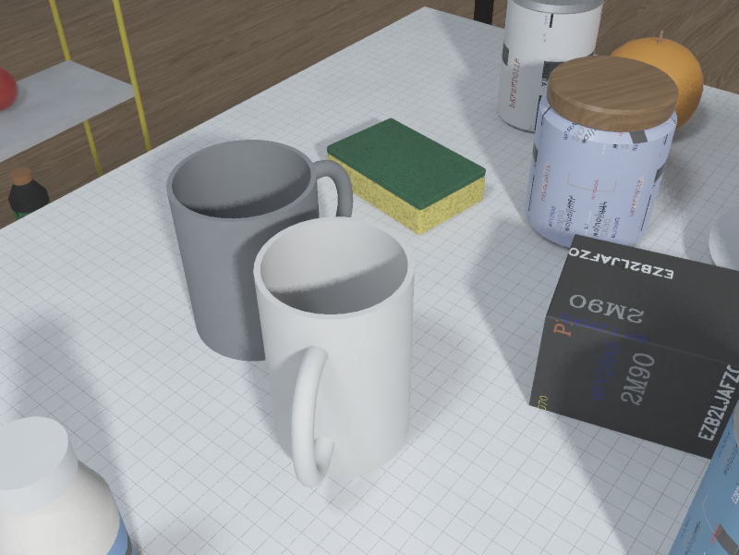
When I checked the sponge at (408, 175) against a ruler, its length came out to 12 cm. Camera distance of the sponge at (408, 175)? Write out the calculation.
Actual size = 12.0 cm (from the question)
Edge pixels: (339, 141), (465, 208)
Size in pixels = √((465 − 339)² + (208 − 141)²) = 143 px
Focal length ≈ 770 px
Distance = focal length × actual size ÷ size in pixels = 770 × 12.0 ÷ 143 = 64.6 cm
